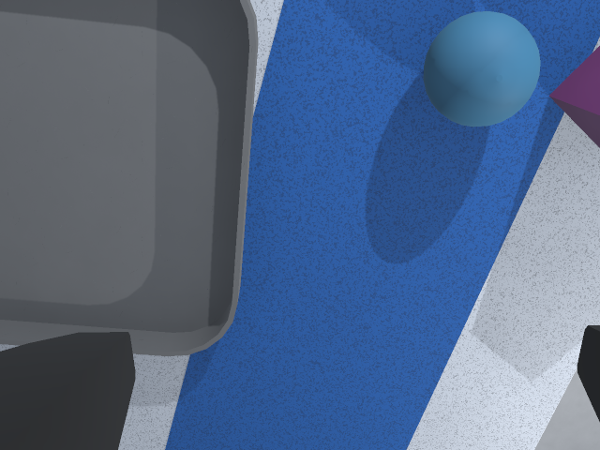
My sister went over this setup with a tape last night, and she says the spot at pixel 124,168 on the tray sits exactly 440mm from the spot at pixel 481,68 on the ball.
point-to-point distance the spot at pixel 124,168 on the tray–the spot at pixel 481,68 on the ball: 440mm
